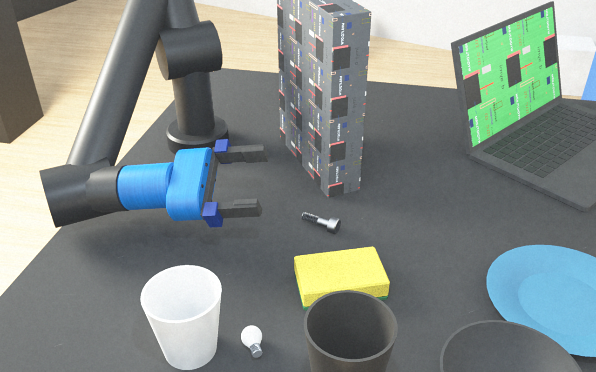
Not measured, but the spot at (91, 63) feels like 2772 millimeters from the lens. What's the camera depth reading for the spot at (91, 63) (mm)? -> 3249
